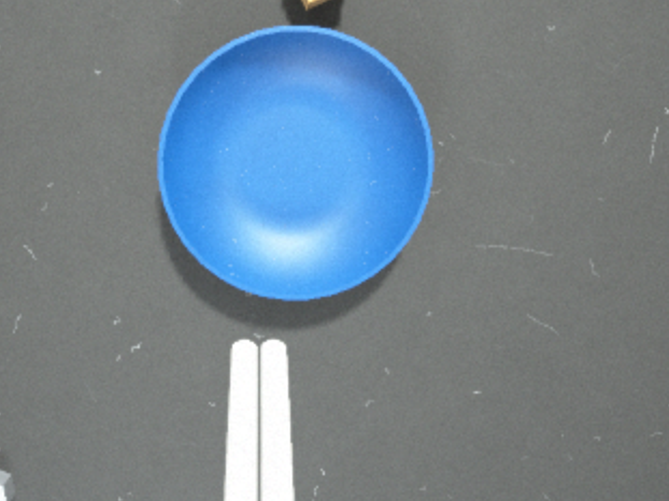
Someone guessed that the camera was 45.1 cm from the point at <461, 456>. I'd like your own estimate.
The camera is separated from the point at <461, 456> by 42.3 cm.
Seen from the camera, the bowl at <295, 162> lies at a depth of 35.6 cm.
